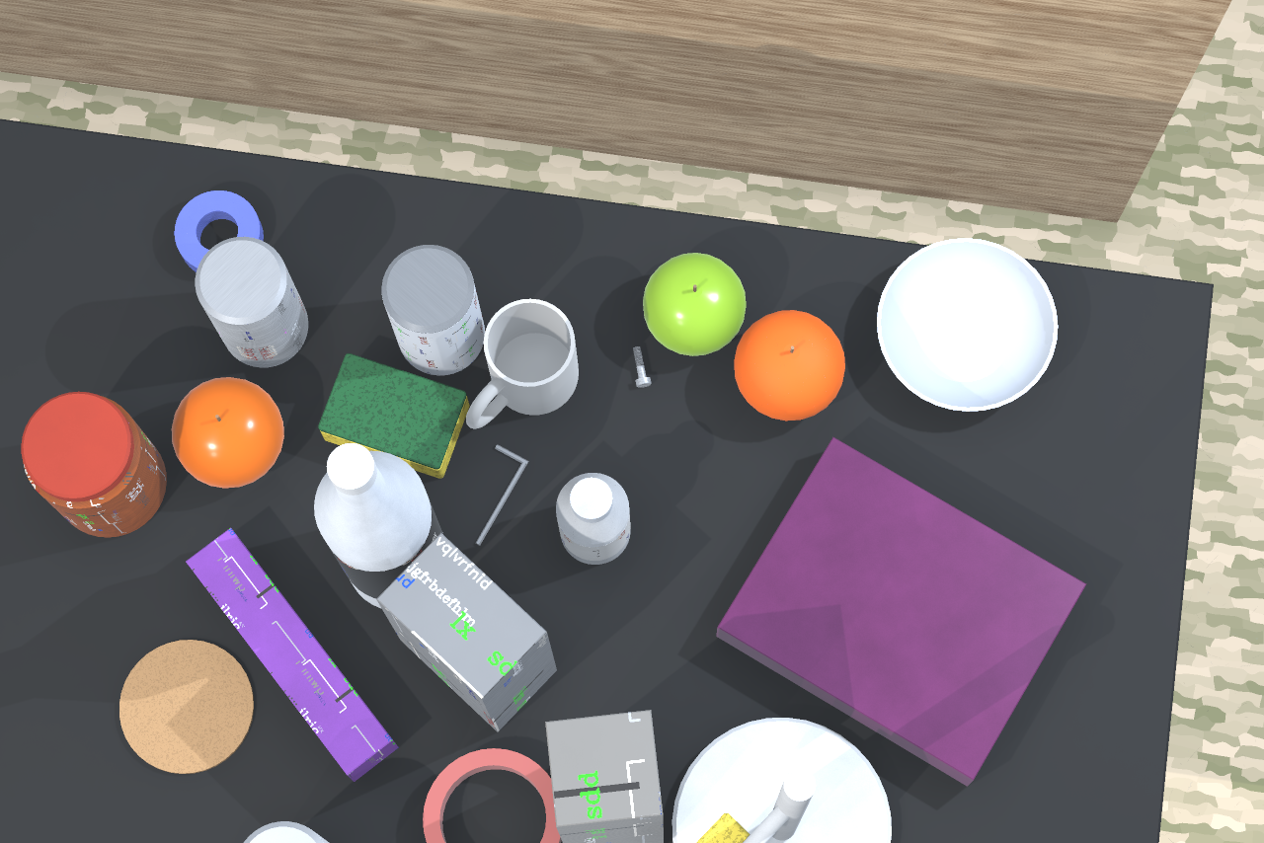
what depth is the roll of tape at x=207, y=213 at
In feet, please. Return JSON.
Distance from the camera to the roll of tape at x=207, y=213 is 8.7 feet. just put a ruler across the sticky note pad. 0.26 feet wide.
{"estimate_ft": 8.7}
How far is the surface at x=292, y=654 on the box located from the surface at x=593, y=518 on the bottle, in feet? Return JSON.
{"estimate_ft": 1.1}
